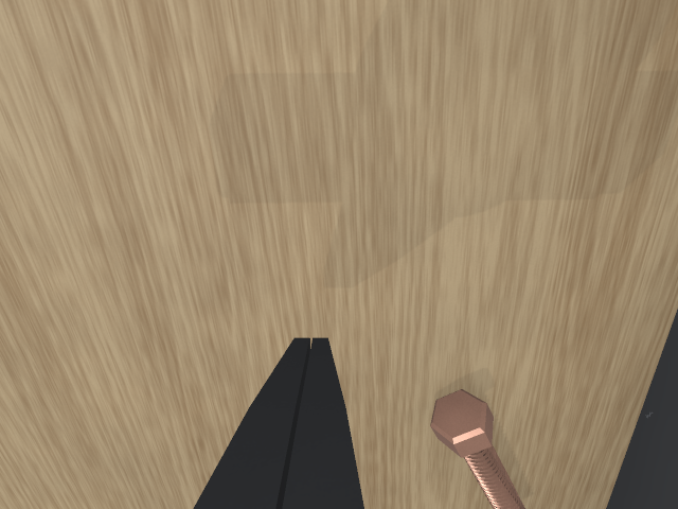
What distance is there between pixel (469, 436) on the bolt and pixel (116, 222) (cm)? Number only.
17.4
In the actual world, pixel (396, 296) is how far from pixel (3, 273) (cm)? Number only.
16.9
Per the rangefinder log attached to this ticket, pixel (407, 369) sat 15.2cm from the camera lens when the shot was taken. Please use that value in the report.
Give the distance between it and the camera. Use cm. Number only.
15.2
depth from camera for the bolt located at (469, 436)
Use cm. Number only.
13.4
